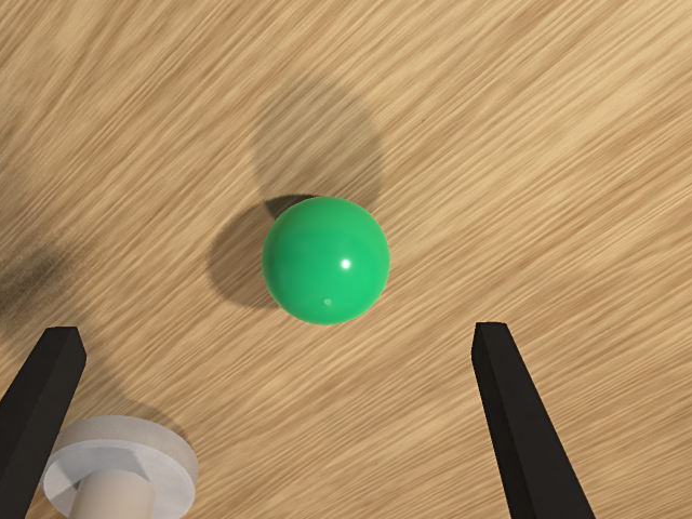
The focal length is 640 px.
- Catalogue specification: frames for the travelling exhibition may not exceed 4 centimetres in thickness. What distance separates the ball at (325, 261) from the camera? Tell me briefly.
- Looks like 24 centimetres.
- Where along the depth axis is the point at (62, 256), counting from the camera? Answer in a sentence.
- The depth is 29 centimetres.
